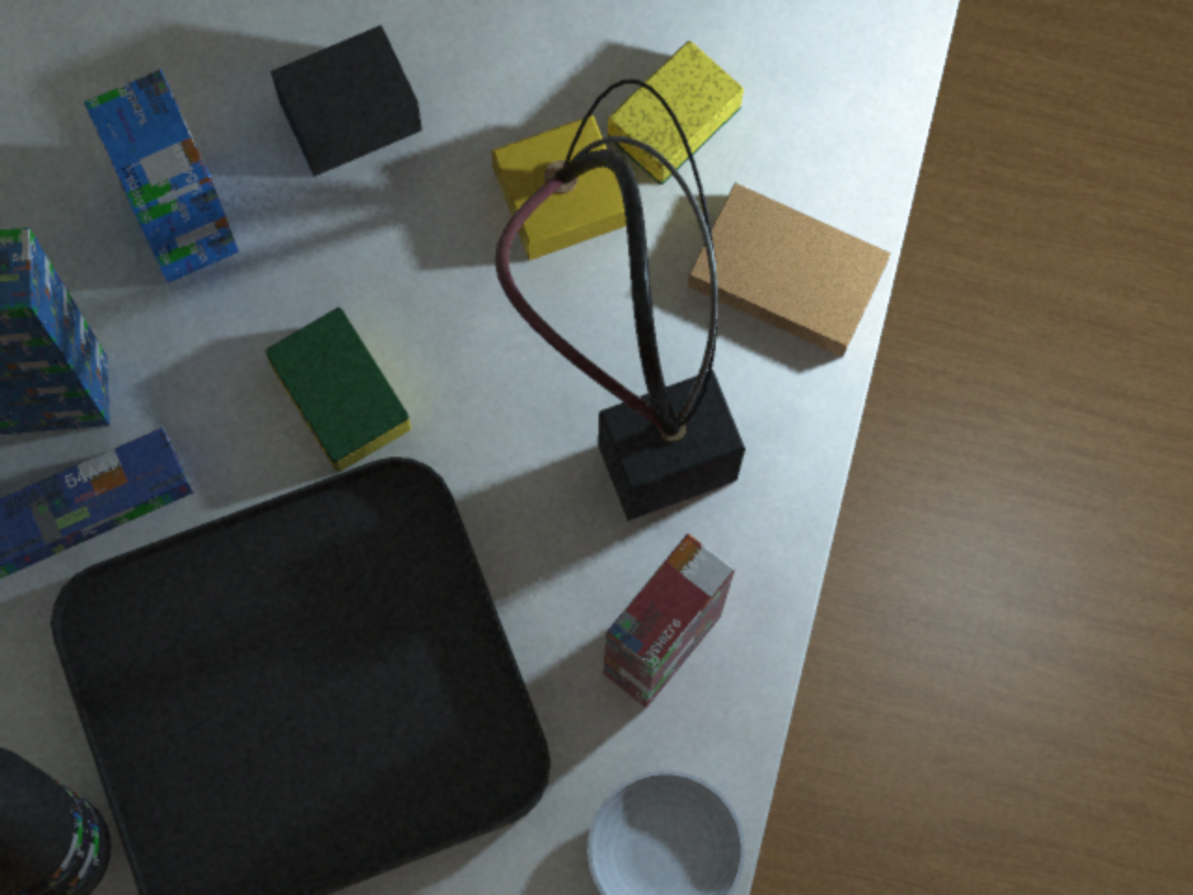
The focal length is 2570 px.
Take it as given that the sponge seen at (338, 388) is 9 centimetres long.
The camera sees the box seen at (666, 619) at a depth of 146 centimetres.
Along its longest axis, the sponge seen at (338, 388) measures 9 centimetres.
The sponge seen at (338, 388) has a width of 5 centimetres.
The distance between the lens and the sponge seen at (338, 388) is 161 centimetres.
